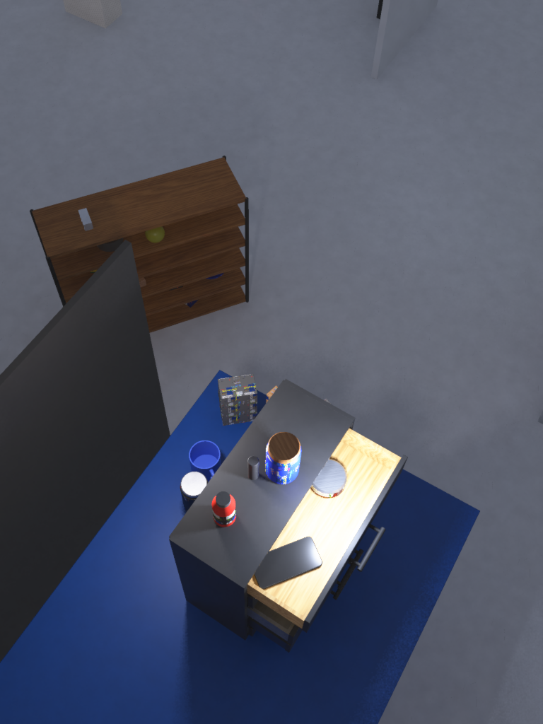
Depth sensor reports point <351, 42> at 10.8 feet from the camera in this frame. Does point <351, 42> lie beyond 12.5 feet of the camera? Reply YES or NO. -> NO
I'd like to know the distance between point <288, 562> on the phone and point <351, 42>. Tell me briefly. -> Straight line: 8.9 feet.
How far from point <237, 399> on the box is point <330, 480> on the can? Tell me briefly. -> 1.2 feet
